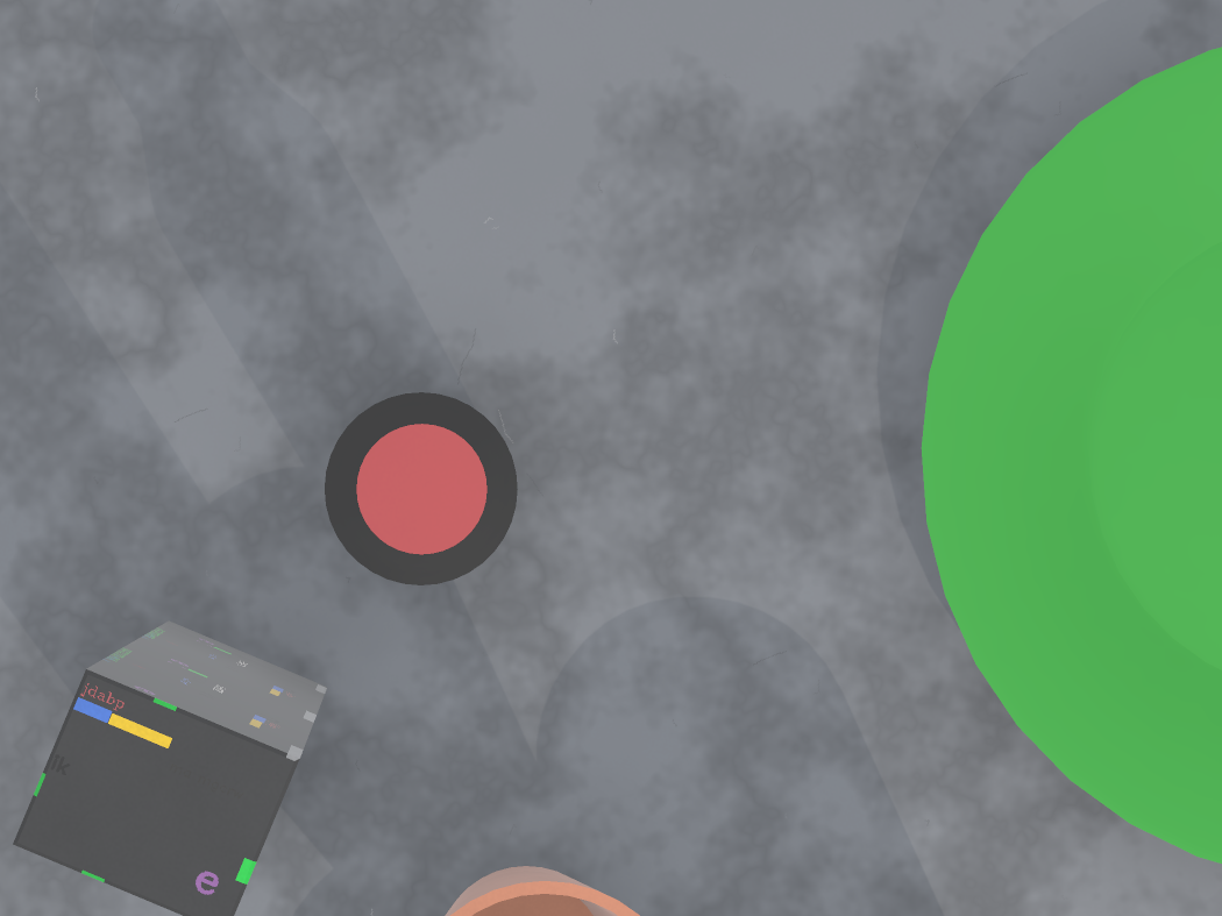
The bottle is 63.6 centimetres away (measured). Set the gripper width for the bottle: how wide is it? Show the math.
Depth ≈ 63.6 cm (as stated)
Opposite edges: (352, 421), (488, 556)
Size in pixels = √((488 − 352)² + (556 − 421)²) = 192 px
Focal length ≈ 2650 px
Physical size = depth × size in pixels ÷ focal length = 63.6 × 192 ÷ 2650 = 4.6 cm
